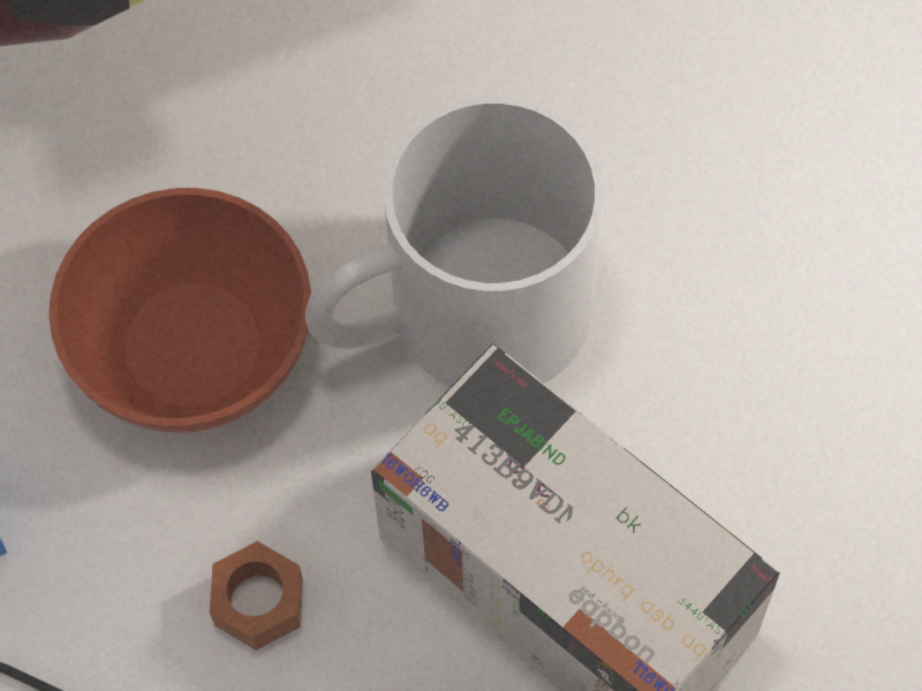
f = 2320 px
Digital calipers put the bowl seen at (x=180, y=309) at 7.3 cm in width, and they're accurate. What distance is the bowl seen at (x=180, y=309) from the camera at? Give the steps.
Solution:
True size ≈ 7.3 cm (as stated)
Edges: (49, 298), (305, 321)
Size in the image = sqrt((305 - 49)^2 + (321 - 298)^2) = 257 px
Depth = focal length * true size / size in the image = 2320 * 7.3 / 257 = 65.9 cm
